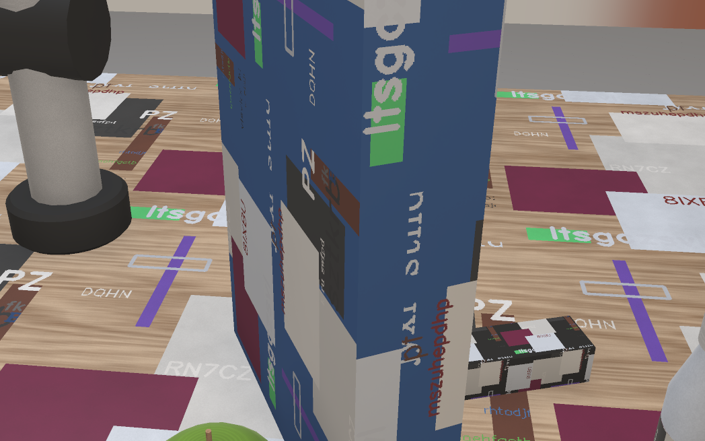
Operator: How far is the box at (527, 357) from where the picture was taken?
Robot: 46.5cm
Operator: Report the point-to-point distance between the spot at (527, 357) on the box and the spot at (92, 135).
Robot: 36.3cm
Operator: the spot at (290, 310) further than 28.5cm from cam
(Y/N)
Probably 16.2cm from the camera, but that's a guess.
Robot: Y
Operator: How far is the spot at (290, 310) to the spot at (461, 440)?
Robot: 13.7cm
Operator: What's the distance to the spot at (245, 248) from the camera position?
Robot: 44.7cm
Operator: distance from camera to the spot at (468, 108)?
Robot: 26.5cm
